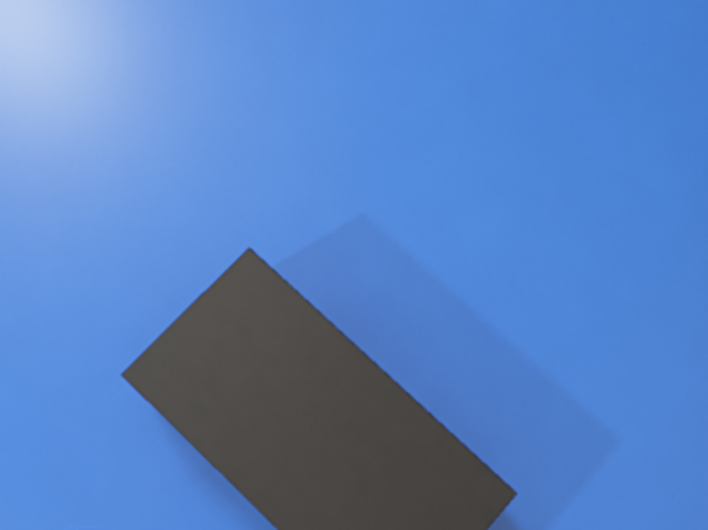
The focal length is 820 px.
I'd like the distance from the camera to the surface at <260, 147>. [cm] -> Around 41.7 centimeters.
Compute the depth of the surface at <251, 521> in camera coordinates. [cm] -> It's 36.7 centimeters away.
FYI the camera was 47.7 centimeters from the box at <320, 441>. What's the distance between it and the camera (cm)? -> It's 47.7 centimeters.
